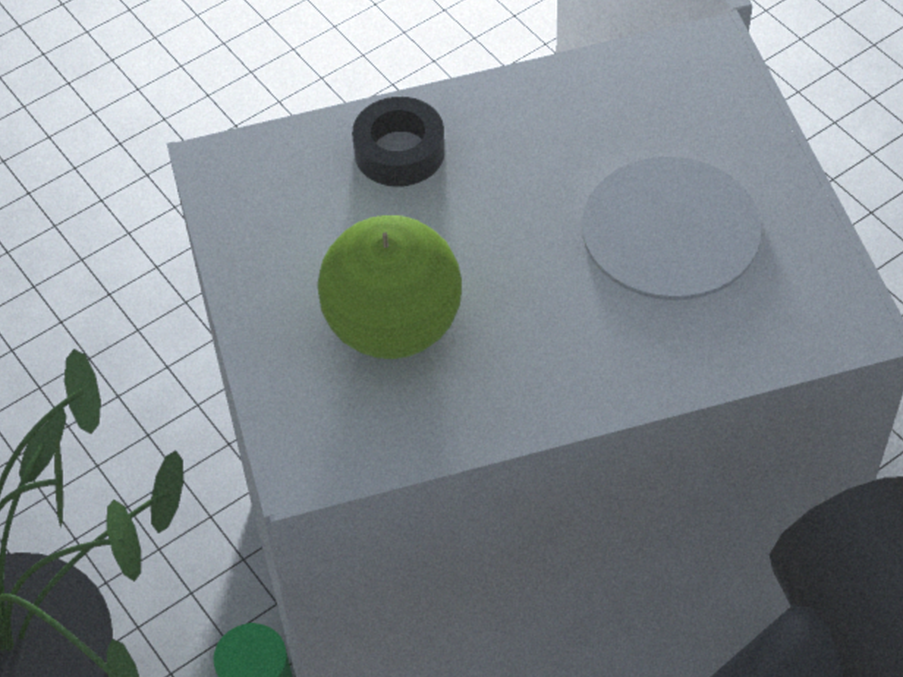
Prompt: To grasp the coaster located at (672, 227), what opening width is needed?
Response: roughly 3.9 inches

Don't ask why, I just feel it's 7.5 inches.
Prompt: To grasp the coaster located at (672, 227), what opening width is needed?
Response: roughly 3.9 inches

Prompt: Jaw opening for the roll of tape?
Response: roughly 2.1 inches

